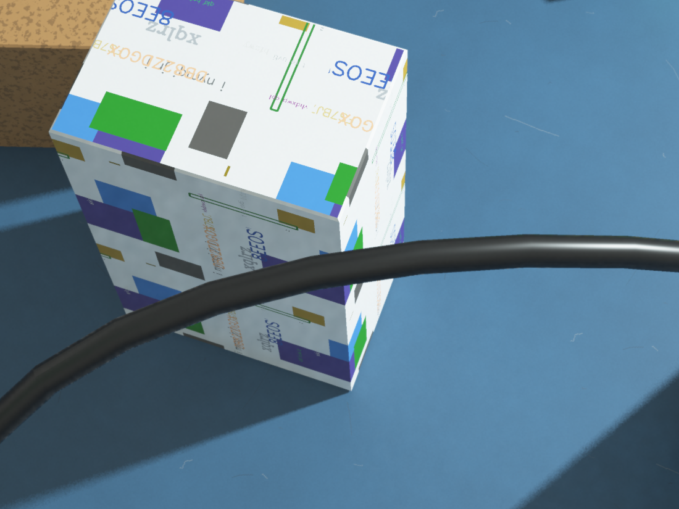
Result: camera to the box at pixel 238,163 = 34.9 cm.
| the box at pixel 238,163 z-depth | 34.9 cm. |
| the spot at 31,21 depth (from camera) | 43.5 cm. |
